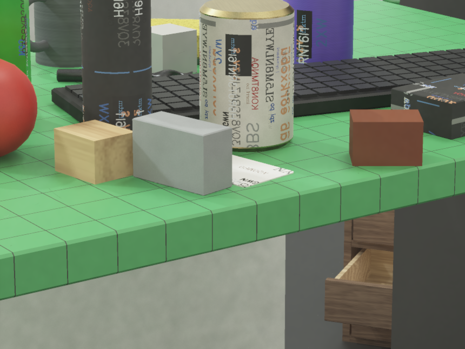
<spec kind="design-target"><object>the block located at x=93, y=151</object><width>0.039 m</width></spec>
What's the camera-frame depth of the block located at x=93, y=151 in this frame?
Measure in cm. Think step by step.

Real size: about 5.9 cm
Opposite edges: (55, 153), (132, 150)
Apparent size = sqrt((132 - 55)^2 + (153 - 150)^2) = 77 px
Focal length: about 1580 px
Distance = focal length * real size / apparent size = 1580 * 5.9 / 77 = 121.1 cm
